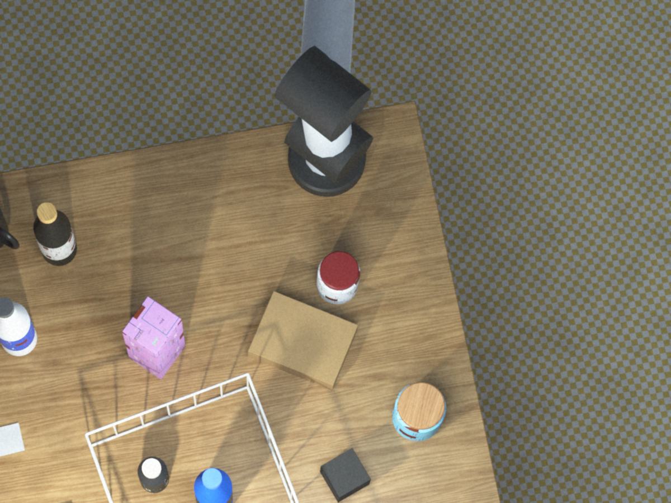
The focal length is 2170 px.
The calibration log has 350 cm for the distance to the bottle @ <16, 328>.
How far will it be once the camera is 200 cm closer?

150 cm

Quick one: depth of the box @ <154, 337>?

346 cm

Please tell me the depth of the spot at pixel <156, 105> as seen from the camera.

461 cm

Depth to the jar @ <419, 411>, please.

354 cm

